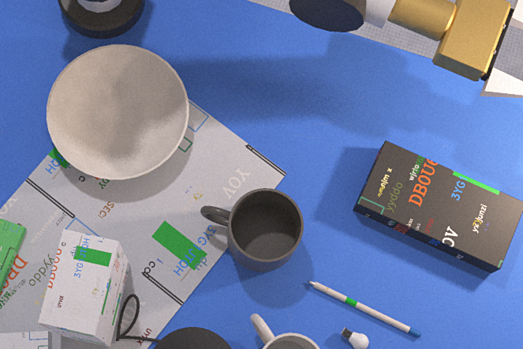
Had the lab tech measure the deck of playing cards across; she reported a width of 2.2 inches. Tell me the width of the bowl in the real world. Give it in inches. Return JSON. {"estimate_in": 6.9}
